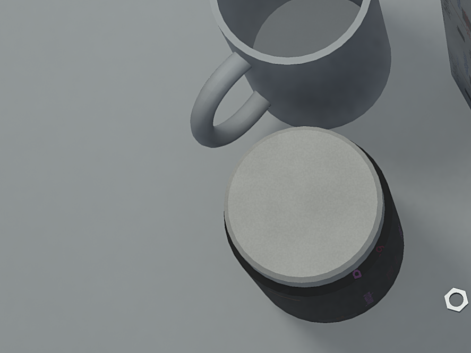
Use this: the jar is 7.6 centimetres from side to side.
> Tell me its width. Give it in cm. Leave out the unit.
7.6
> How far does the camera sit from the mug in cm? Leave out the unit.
97.7
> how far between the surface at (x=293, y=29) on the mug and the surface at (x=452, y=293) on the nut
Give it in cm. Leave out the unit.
15.9
